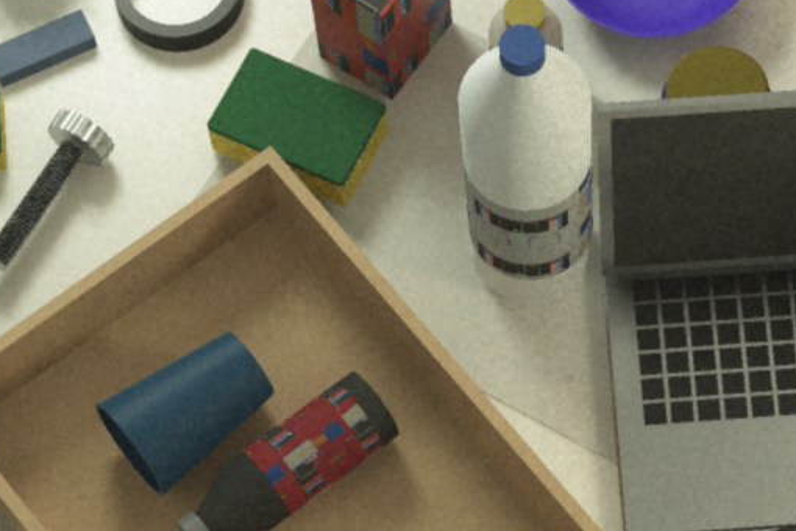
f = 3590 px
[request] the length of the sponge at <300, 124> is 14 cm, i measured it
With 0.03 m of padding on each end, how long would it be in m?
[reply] 0.2 m
